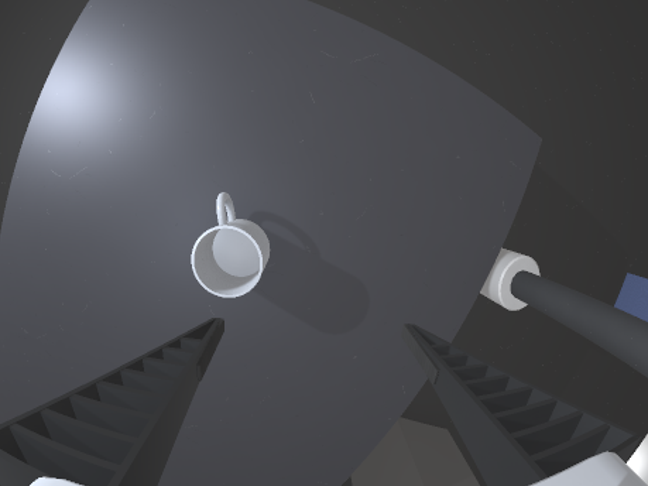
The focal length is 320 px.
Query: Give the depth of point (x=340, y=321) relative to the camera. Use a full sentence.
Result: The z-distance from the camera to point (x=340, y=321) is 17.8 inches.
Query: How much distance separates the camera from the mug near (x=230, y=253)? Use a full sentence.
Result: The mug near (x=230, y=253) has a depth from the camera of 16.6 inches.
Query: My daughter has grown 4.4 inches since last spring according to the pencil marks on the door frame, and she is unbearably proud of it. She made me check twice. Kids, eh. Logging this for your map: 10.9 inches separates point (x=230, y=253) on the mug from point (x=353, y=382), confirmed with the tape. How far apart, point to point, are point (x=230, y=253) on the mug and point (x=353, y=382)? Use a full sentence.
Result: Between point (x=230, y=253) on the mug and point (x=353, y=382), the distance is 10.9 inches.
